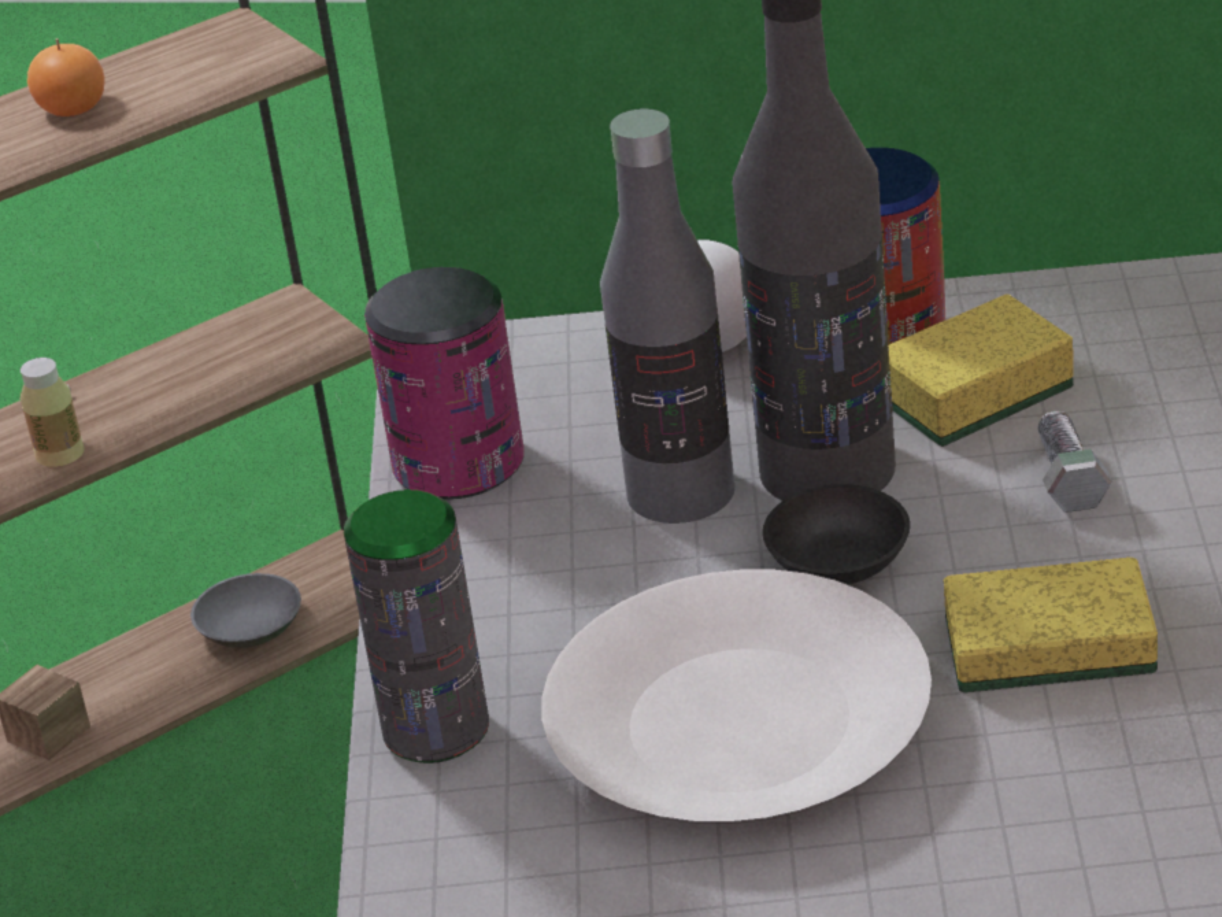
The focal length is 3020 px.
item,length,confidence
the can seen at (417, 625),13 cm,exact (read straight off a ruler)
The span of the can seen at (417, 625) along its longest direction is 13 cm.
